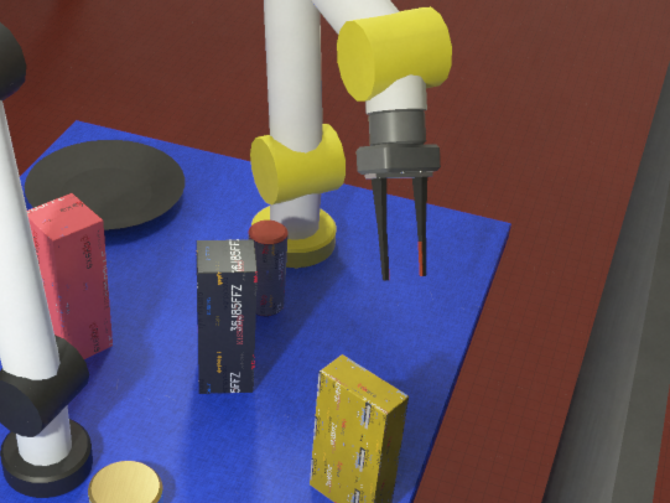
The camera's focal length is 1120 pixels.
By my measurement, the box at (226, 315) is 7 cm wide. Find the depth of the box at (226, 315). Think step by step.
Real size = 7.0 cm (given)
Opposite edges: (197, 316), (255, 316)
Size in the image = 255 - 197 = 58 px
Depth = focal length * real size / size in the image = 1120 * 7.0 / 58 = 135.2 cm
